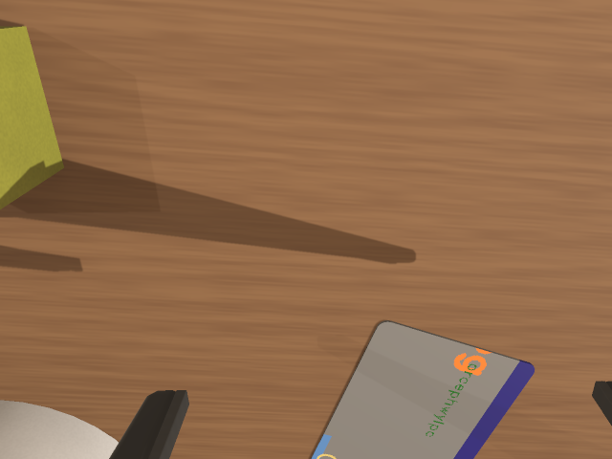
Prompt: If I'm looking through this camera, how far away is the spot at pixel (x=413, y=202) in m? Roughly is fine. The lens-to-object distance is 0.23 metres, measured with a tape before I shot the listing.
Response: 0.23 metres.

